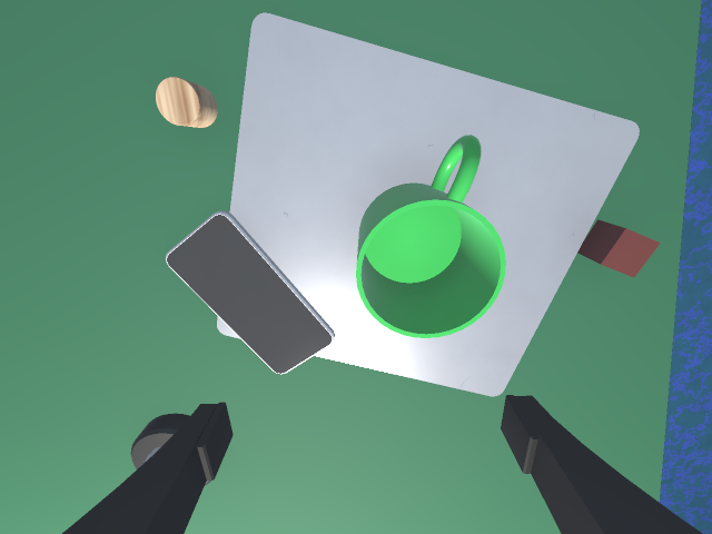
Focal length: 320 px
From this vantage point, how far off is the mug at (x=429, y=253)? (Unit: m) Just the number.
0.262
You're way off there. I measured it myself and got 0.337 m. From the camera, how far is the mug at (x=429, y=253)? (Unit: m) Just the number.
0.337
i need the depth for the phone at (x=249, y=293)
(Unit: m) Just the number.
0.353
